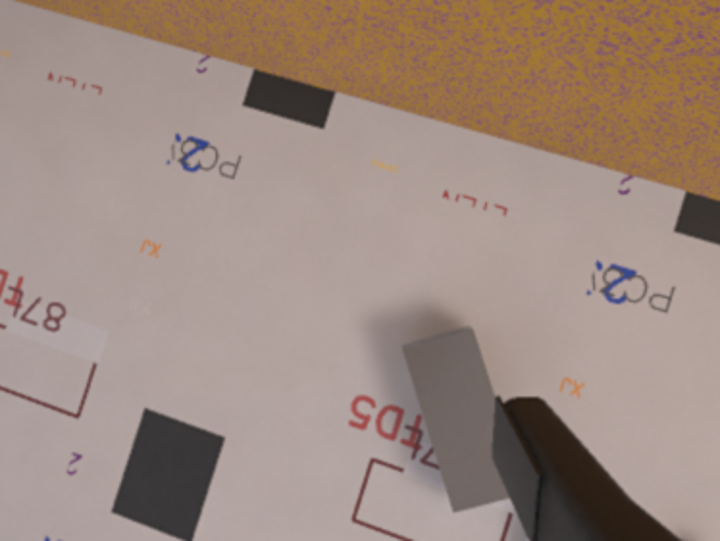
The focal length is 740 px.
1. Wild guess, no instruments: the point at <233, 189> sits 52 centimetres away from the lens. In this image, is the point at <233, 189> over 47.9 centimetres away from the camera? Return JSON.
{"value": false}
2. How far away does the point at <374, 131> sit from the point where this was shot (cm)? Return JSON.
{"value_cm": 32.4}
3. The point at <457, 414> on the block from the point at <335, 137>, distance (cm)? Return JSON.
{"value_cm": 12.7}
